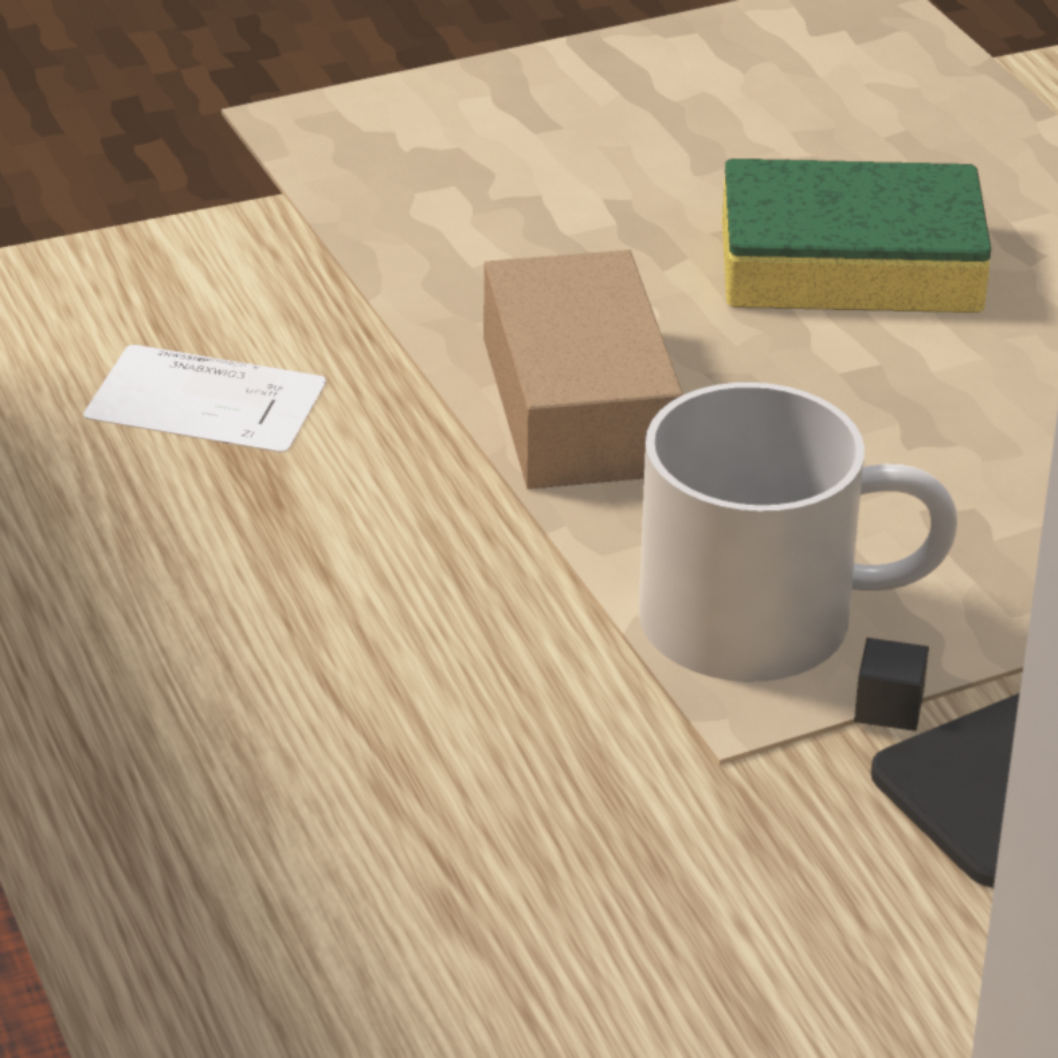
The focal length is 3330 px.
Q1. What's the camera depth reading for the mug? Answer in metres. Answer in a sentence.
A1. The mug sits about 1.179m away.

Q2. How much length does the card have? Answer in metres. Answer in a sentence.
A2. I'd put the card at 0.085m.

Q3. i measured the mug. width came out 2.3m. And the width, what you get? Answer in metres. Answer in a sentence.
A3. That 2.3m doesn't fit this picture. I'd estimate 0.115m.

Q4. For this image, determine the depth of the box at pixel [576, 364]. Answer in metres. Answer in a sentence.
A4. I'd estimate 1.301m.

